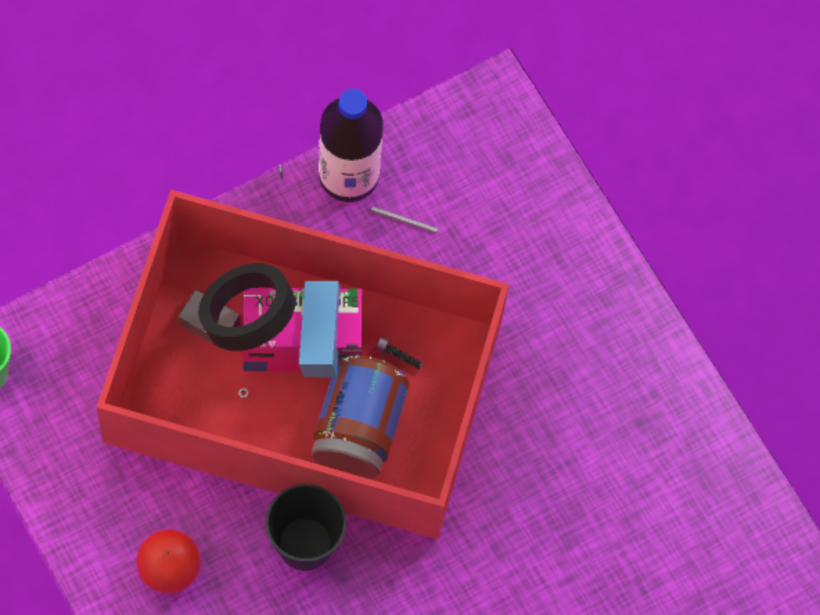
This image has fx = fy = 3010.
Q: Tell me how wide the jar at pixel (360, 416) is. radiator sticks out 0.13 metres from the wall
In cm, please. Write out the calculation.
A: Distance ≈ 322.6 cm
Opposite edges: (323, 403), (397, 426)
Size in pixels = √((397 - 323)² + (426 - 403)²) = 77 px
Actual size = distance · size in pixels / focal length = 322.6 · 77 / 3010 = 8.3 cm
